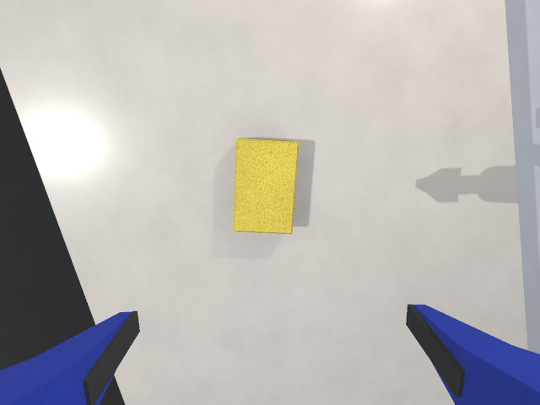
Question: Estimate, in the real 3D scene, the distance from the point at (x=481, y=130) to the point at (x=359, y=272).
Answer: 23.1 centimetres.

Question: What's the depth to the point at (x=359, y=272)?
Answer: 43.7 centimetres.

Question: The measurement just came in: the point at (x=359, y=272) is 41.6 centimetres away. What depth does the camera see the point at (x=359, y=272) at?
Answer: 41.6 centimetres.

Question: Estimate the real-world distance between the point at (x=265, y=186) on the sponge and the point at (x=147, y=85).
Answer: 16.9 centimetres.

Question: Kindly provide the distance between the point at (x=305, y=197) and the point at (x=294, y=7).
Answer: 20.5 centimetres.

